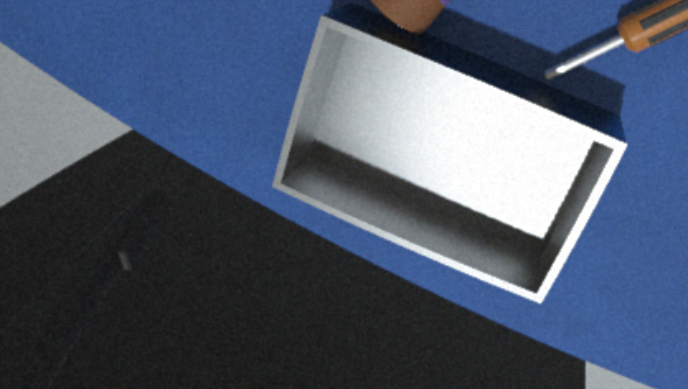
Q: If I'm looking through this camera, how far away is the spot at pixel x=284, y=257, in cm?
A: 86.4
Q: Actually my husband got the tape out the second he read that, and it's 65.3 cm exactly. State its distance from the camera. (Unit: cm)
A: 65.3
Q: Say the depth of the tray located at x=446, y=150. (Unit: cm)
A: 23.3
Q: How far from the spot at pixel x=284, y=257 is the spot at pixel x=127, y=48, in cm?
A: 40.8
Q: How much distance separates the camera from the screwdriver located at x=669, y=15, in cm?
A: 17.4
